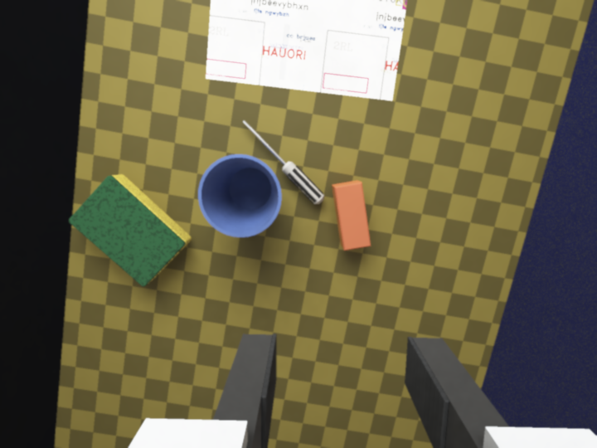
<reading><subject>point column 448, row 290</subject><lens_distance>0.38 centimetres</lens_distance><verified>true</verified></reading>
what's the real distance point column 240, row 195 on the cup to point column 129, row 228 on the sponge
Around 12.6 centimetres.

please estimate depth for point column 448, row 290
It looks closer to 46.6 centimetres, so I'd double-check that 0.38 centimetres.

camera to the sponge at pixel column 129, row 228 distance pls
Around 41.5 centimetres.

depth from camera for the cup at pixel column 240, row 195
Around 43.9 centimetres.

